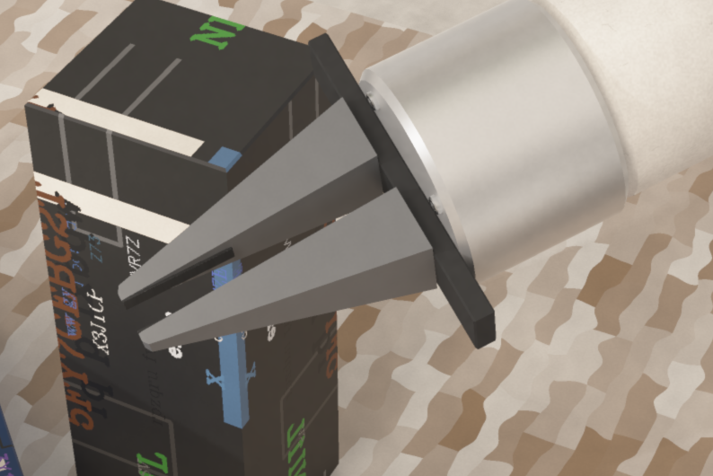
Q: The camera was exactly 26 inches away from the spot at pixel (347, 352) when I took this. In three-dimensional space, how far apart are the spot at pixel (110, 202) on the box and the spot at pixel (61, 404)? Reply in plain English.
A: I get 6 inches.
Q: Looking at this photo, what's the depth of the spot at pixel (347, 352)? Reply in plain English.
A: Based on your figure, 26 inches.
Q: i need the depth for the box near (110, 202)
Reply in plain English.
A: The depth is 20 inches.
